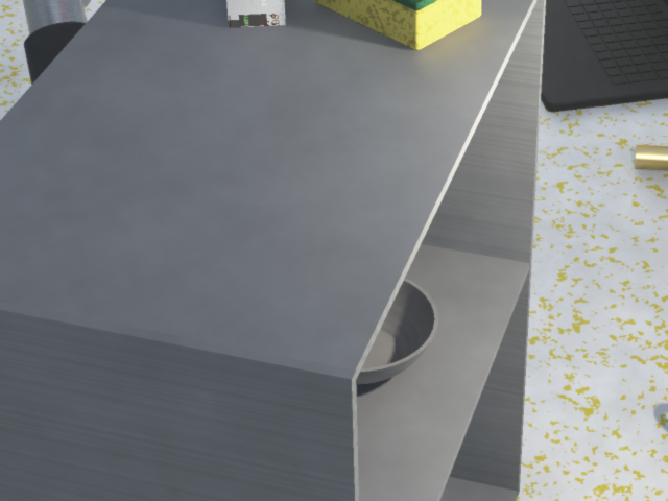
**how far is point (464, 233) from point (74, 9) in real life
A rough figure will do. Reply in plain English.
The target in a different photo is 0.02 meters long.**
Roughly 0.46 meters.

